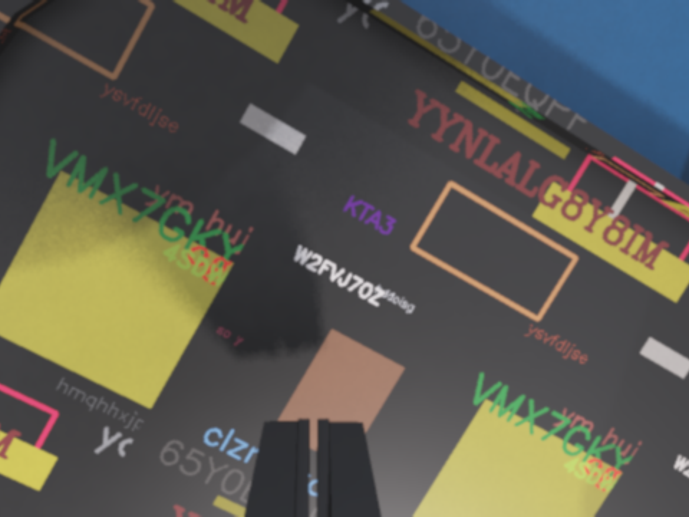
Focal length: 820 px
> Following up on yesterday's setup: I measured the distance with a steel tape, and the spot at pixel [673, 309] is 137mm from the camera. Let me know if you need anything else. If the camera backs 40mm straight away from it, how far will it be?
177mm.
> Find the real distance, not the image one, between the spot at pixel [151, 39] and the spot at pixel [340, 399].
Approximately 62mm.
